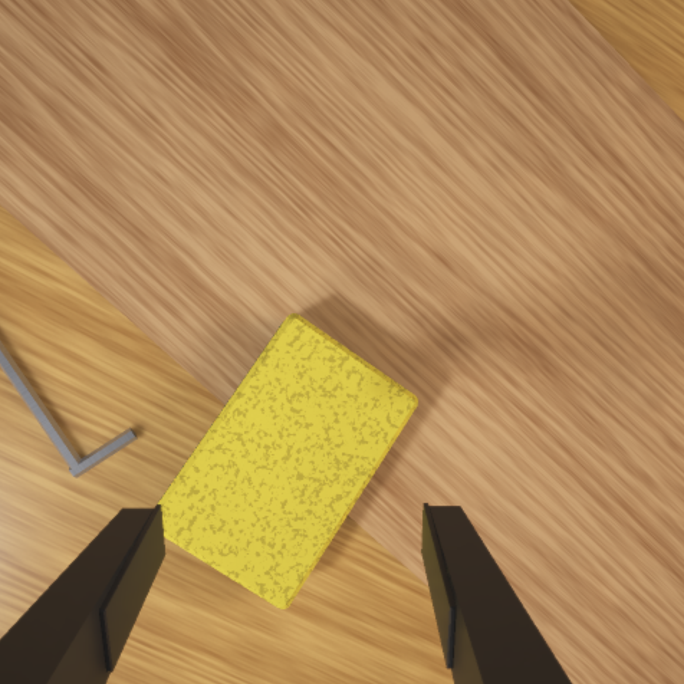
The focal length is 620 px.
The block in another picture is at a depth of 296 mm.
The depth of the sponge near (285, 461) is 223 mm.
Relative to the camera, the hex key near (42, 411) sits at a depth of 231 mm.
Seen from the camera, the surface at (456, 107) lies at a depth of 268 mm.
